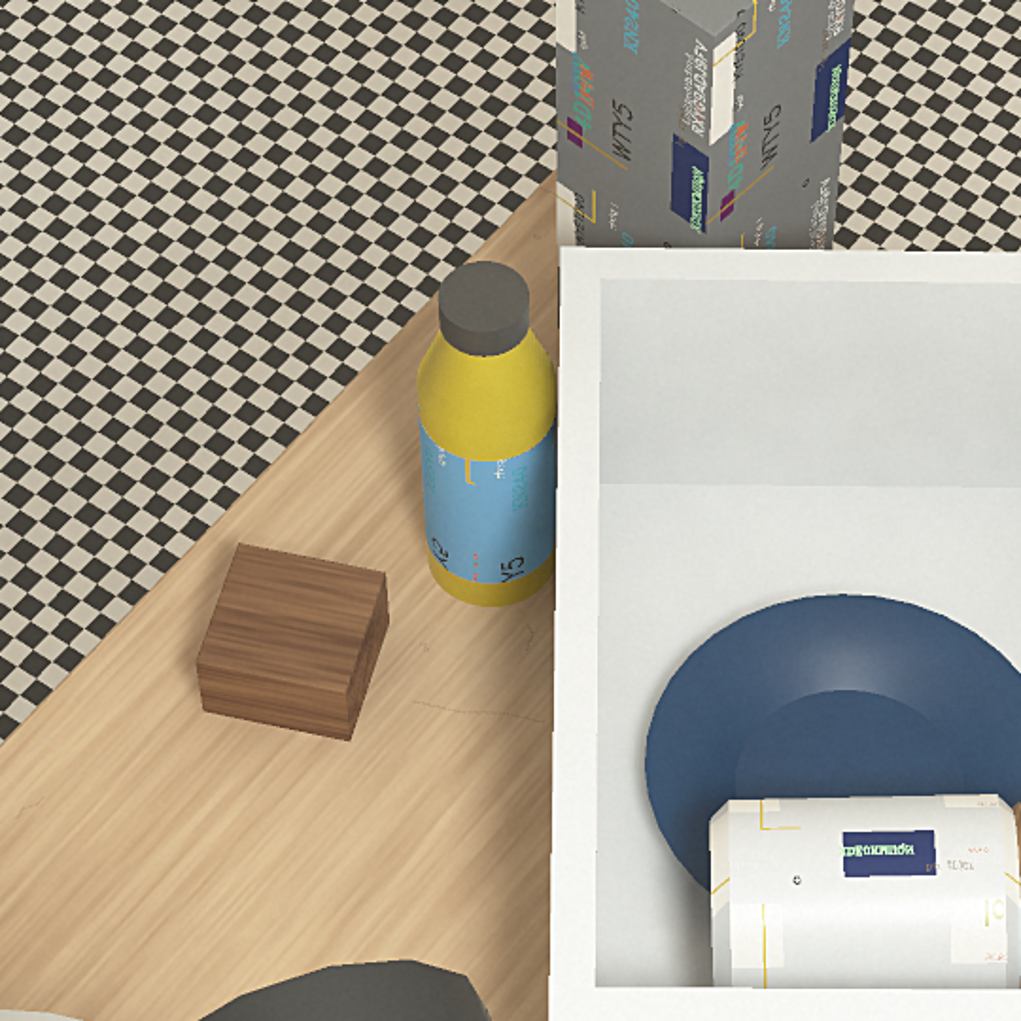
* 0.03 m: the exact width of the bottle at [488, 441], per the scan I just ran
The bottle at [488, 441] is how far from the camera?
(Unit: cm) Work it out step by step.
True size: about 3.0 cm (given)
Edges: (420, 436), (556, 431)
Apparent size = sqrt((556 - 420)^2 + (436 - 431)^2) = 136 px
Focal length: about 3730 px
Distance = focal length * true size / apparent size = 3730 * 3.0 / 136 = 82.3 cm
